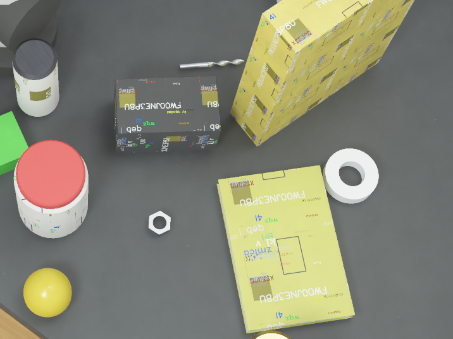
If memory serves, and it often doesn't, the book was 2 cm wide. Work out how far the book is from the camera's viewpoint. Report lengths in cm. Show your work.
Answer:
Real span ~ 12.9 cm
Edges: (231, 259), (337, 238)
Span in the image = sqrt((337 - 231)**2 + (259 - 238)**2) = 108 px
Focal length ~ 1220 px
Depth = focal length * real span / span in the image = 1220 * 12.9 / 108 = 145.7 cm
